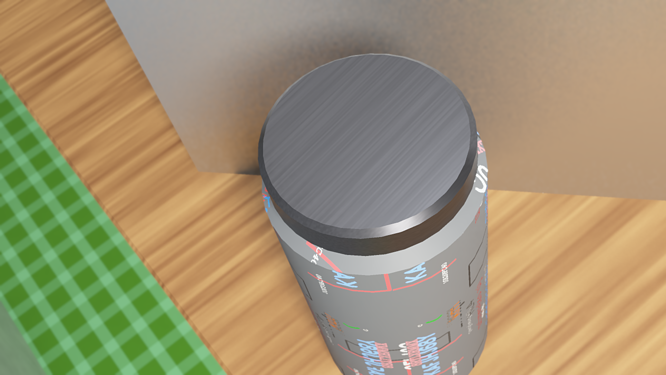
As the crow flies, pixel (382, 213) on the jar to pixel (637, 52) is 13.3 centimeters.
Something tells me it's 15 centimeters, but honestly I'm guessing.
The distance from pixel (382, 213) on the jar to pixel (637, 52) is 13.3 centimeters.
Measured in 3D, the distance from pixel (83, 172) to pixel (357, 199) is 25.3 centimeters.
